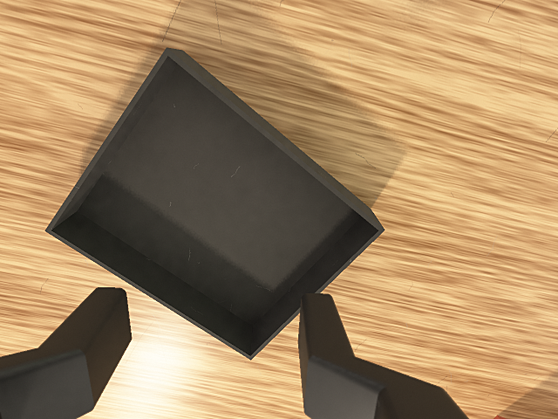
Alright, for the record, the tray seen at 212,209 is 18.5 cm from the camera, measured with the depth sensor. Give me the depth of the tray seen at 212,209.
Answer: 18.5 cm
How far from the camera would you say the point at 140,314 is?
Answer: 21.2 cm
